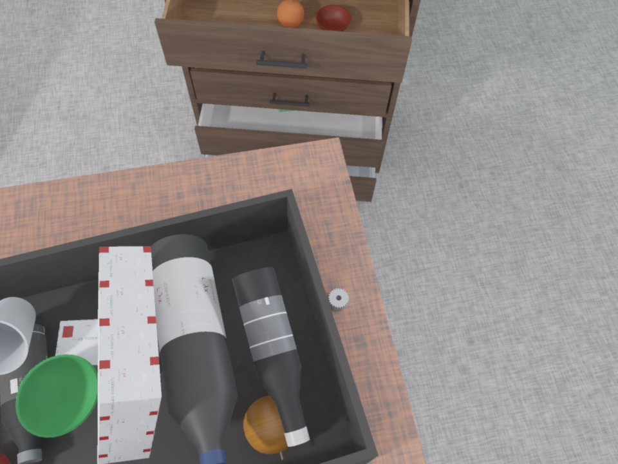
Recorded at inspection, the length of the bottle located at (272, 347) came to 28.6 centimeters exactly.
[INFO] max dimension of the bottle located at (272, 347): 28.6 centimeters
